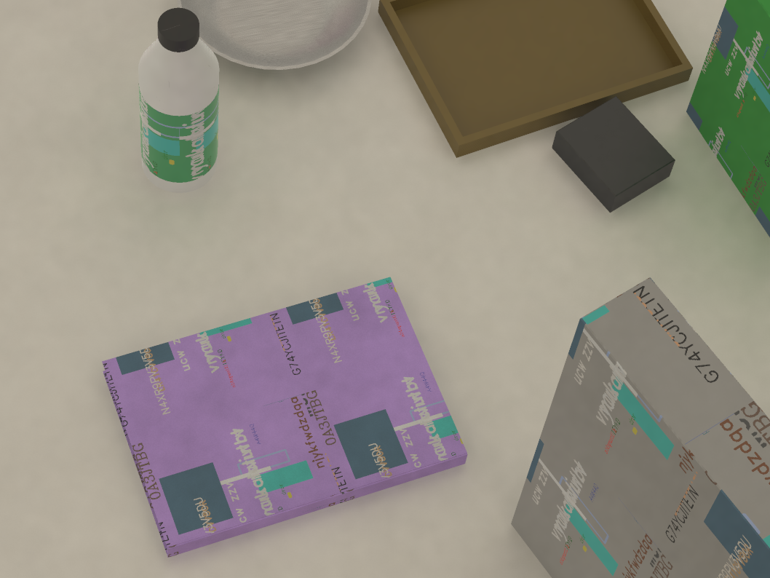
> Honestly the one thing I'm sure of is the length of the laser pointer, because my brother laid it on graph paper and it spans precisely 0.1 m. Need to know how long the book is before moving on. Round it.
Estimated 0.2 m.
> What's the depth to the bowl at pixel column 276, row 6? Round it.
It's about 1.7 m away.
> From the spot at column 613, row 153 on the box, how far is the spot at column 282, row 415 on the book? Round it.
Roughly 0.3 m in a straight line.
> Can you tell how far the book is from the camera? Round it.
The book sits about 1.5 m away.
